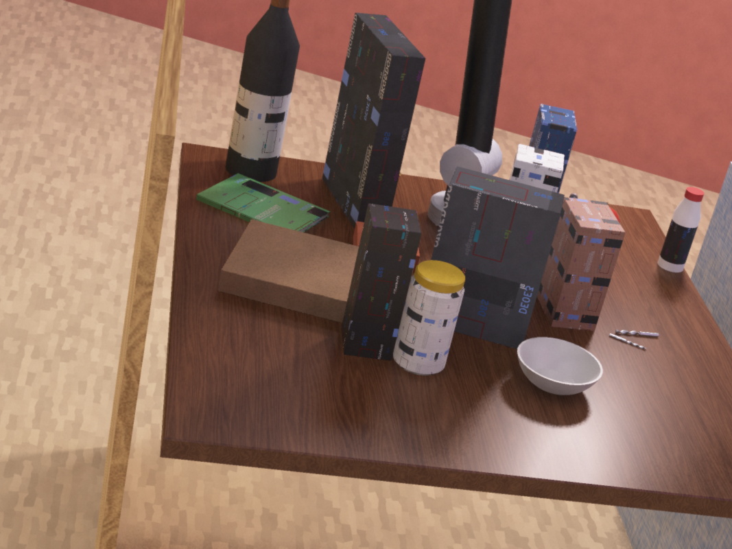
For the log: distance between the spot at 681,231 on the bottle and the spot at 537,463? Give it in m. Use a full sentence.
A straight line from the spot at 681,231 on the bottle to the spot at 537,463 would be 0.7 metres long.
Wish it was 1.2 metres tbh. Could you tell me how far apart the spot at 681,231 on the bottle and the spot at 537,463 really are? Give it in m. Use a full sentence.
A string stretched from the spot at 681,231 on the bottle to the spot at 537,463 would measure 0.7 metres.
